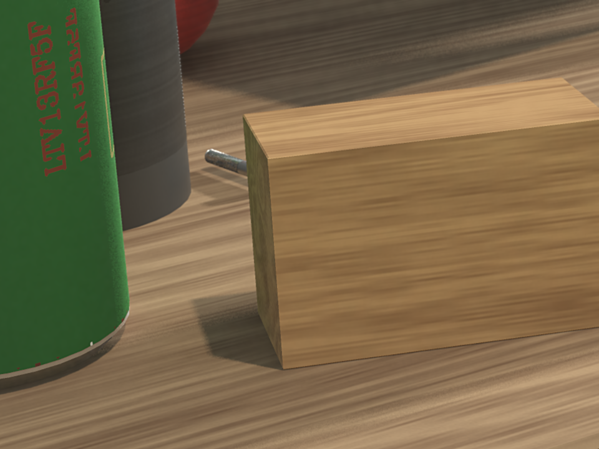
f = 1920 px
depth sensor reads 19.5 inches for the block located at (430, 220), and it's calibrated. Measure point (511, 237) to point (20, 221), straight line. I get 5 inches.
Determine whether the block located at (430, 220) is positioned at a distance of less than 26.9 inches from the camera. Yes
